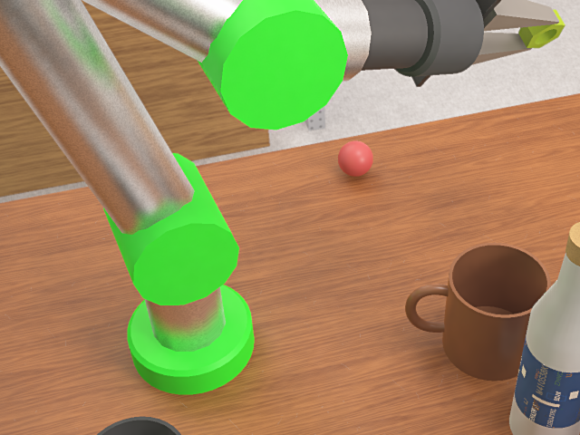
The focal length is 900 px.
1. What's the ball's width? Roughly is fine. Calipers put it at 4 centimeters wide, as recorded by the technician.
4 centimeters
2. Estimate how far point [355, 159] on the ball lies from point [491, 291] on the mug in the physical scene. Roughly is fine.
approx. 24 centimeters
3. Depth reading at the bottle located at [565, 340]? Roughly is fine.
approx. 69 centimeters
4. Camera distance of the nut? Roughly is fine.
approx. 80 centimeters
